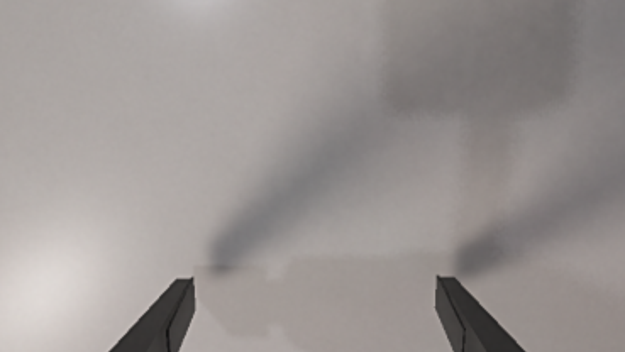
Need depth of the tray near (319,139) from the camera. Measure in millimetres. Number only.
157
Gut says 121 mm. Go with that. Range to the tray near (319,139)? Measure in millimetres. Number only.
157
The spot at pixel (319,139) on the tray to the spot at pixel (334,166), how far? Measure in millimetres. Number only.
10
